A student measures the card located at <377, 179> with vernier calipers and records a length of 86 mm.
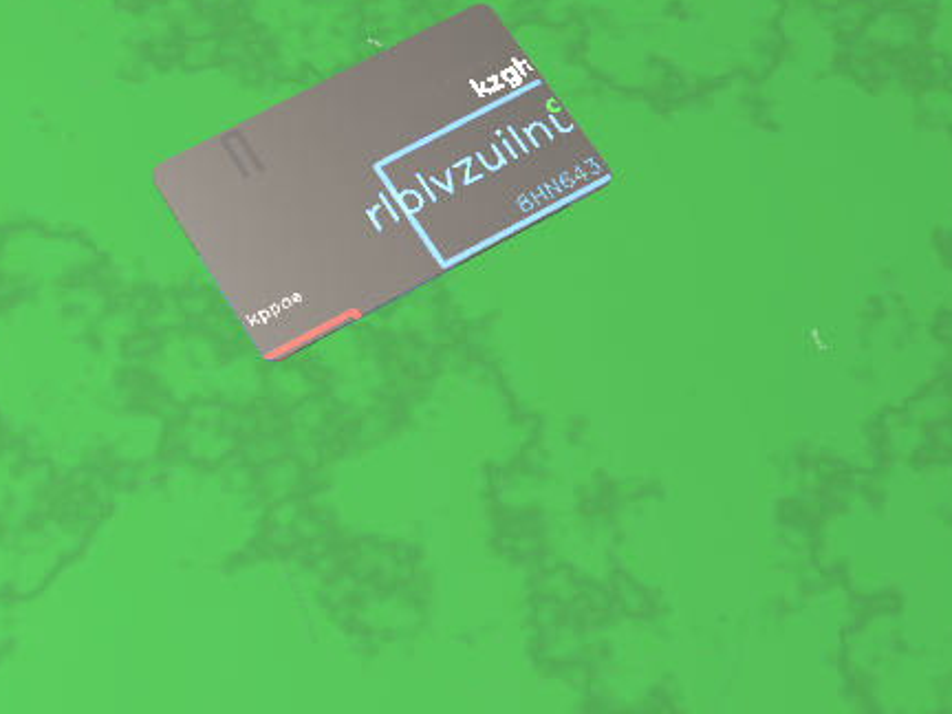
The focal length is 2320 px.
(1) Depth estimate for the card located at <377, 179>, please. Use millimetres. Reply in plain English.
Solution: The card located at <377, 179> is at a depth of 499 mm.
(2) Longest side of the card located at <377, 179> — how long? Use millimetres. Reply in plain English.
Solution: Along its longest axis, the card located at <377, 179> measures 86 mm.
